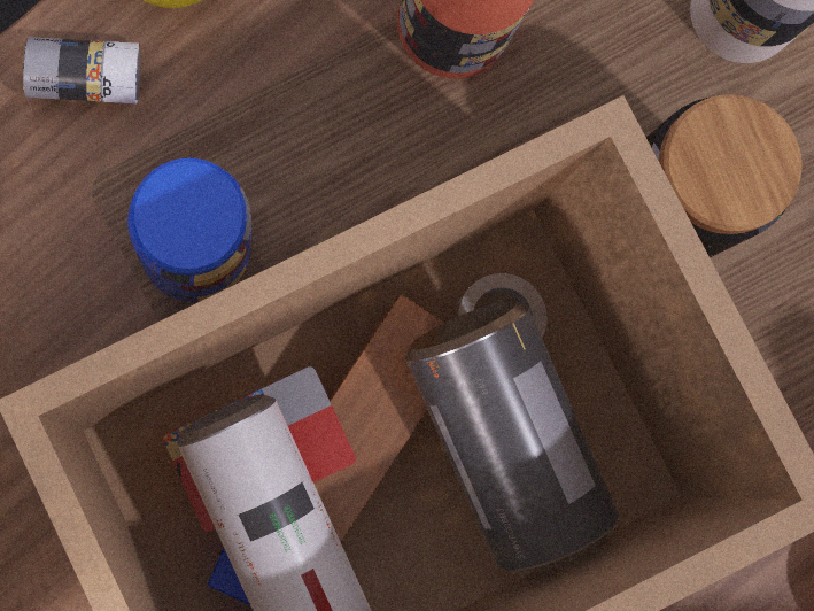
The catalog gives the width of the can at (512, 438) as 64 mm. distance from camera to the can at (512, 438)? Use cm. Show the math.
Physical span = 6.4 cm (your figure)
Opposite edges: (452, 466), (573, 412)
Span in pixels = √((573 - 452)² + (466 - 412)²) = 133 px
Focal length ≈ 1850 px
Distance from the camera = focal length · physical span / span in pixels = 1850 · 6.4 / 133 = 89.0 cm
